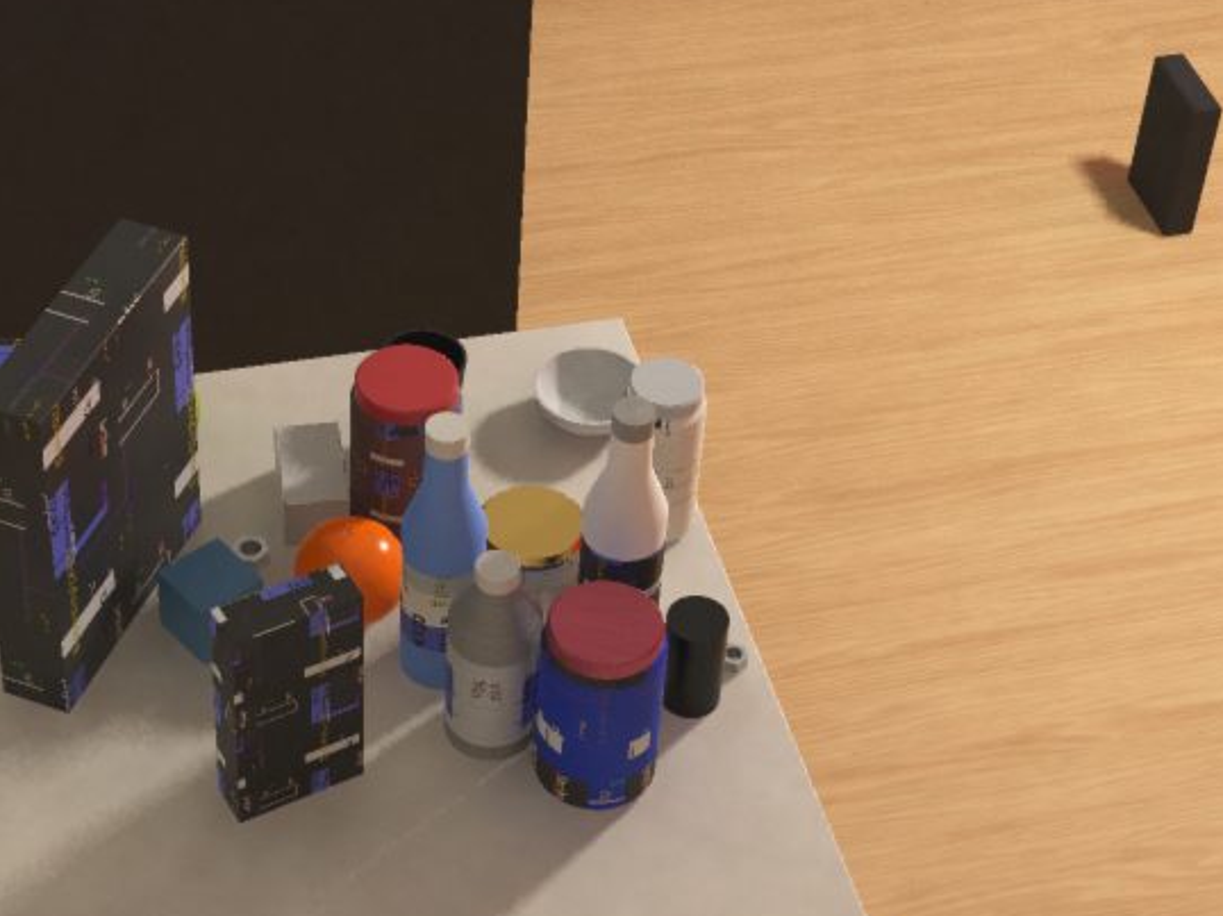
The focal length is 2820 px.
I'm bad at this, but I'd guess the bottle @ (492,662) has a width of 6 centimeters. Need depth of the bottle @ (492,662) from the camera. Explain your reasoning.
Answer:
Actual size ≈ 6.2 cm
Opposite edges: (445, 652), (536, 658)
Size in the image = √((536 − 445)² + (658 − 652)²) = 91 px
Distance from the camera = focal length × actual size ÷ size in the image = 2820 × 6.2 ÷ 91 = 192.1 cm
